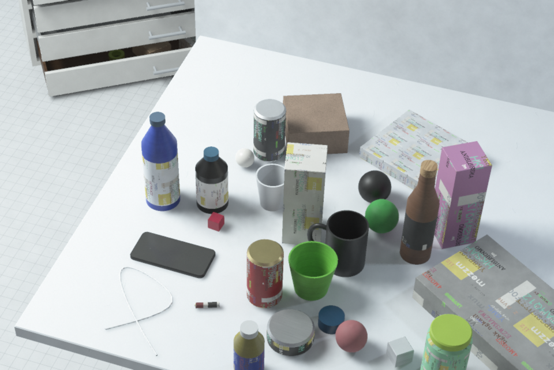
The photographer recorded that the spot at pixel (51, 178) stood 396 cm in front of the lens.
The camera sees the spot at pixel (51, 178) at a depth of 396 cm.
